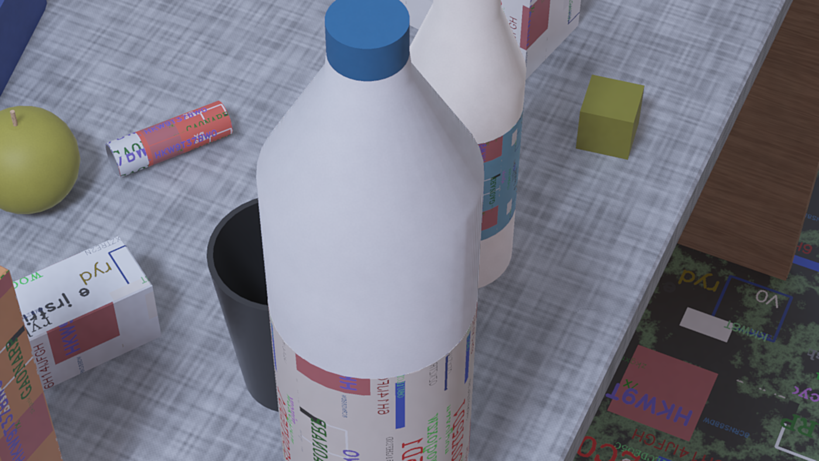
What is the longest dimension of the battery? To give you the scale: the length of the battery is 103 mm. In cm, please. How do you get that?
Physical span = 10.3 cm (as stated)
So the length is 10.3 cm.
